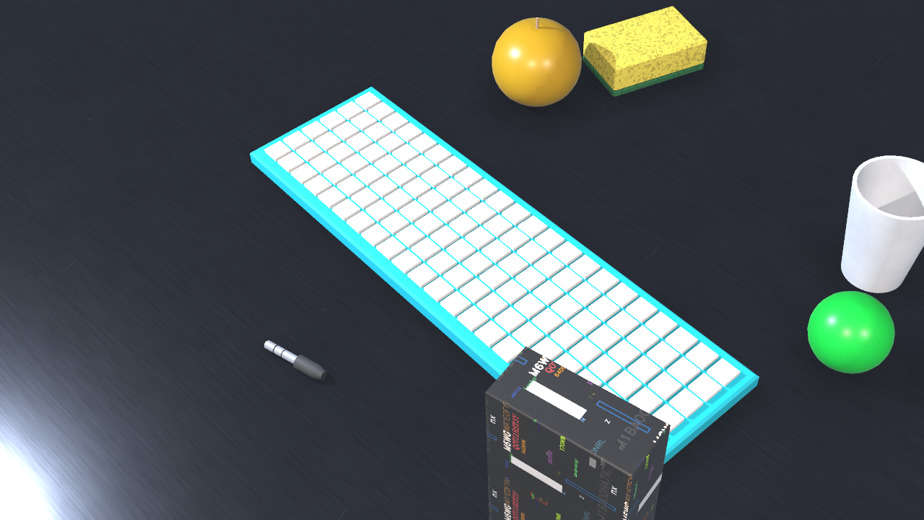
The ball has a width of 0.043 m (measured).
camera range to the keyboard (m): 0.667
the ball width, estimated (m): 0.043
